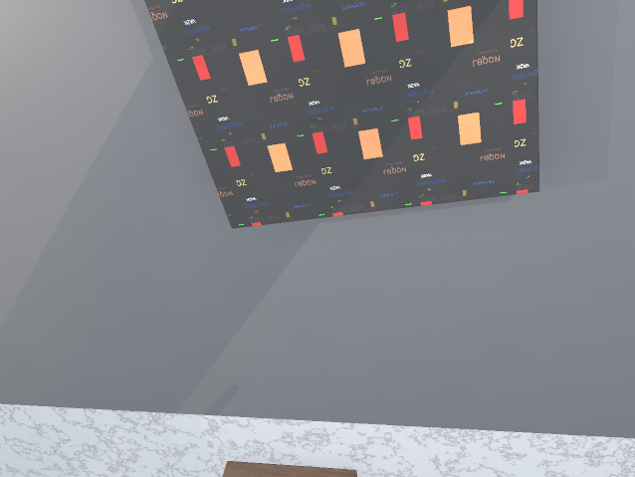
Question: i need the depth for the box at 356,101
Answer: 291 mm

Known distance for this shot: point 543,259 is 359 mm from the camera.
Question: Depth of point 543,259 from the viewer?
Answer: 359 mm

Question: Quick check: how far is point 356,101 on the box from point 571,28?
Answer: 114 mm

